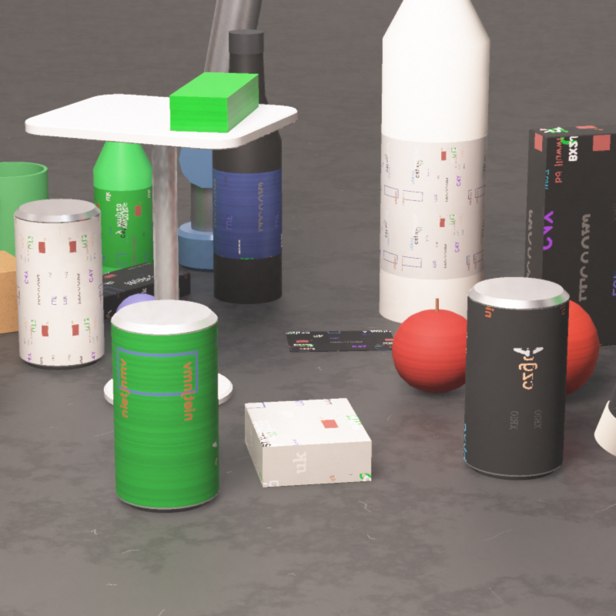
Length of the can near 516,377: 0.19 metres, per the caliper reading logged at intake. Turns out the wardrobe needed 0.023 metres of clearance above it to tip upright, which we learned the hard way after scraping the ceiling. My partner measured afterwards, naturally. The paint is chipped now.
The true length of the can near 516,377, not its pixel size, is 0.19 metres.
